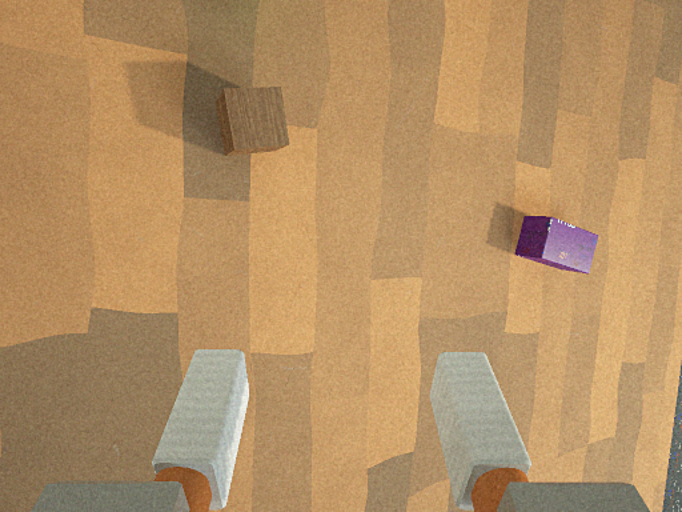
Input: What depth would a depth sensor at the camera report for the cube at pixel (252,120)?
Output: around 258 mm
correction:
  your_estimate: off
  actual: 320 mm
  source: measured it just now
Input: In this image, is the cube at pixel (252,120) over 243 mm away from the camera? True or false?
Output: true
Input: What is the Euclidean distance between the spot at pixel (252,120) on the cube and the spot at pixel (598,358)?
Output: around 591 mm
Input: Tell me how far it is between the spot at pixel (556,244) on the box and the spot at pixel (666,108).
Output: around 332 mm
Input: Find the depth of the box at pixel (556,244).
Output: around 485 mm
